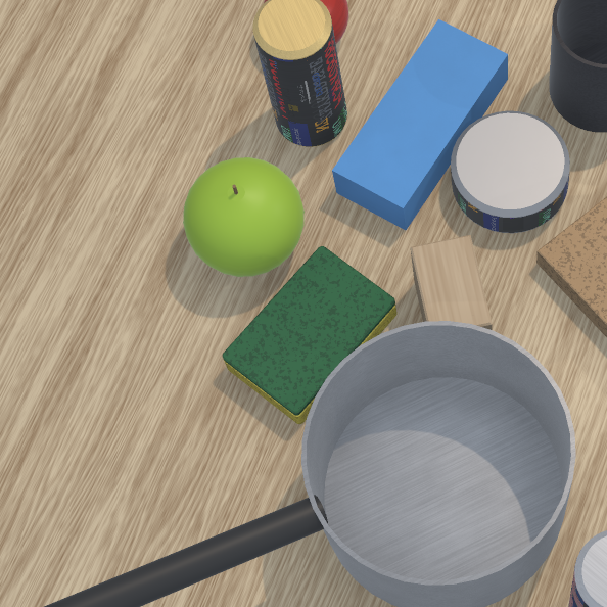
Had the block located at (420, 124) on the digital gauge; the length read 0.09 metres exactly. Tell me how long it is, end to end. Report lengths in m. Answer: 0.09
